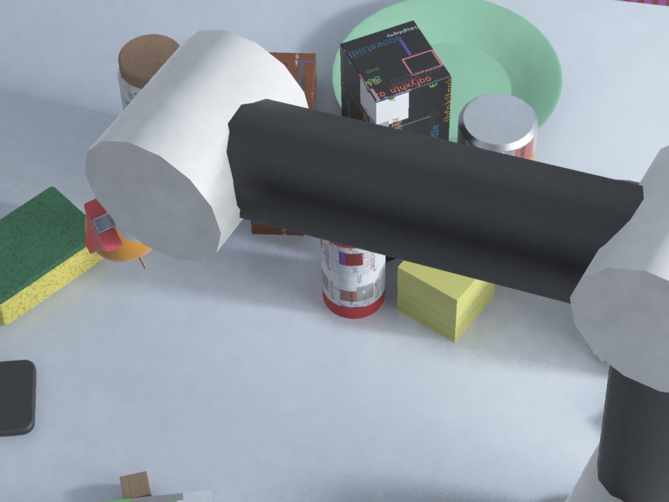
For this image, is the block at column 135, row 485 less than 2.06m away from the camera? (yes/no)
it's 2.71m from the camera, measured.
No.

